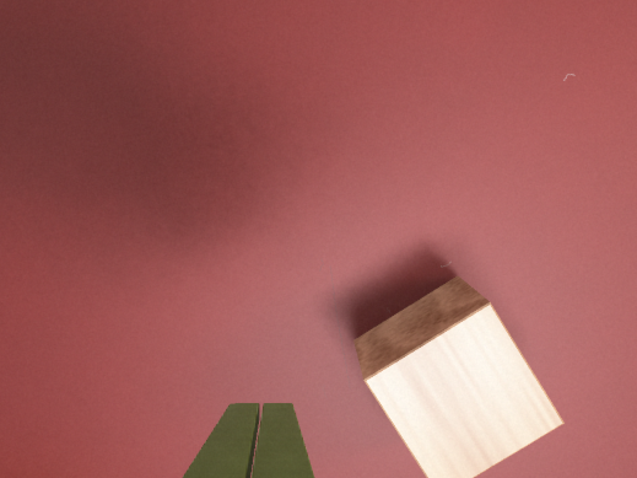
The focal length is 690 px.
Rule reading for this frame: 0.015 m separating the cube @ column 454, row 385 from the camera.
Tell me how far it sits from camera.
That 0.015 m doesn't fit this picture. I'd estimate 0.206 m.

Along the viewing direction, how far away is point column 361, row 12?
It's roughly 0.235 m from the lens.

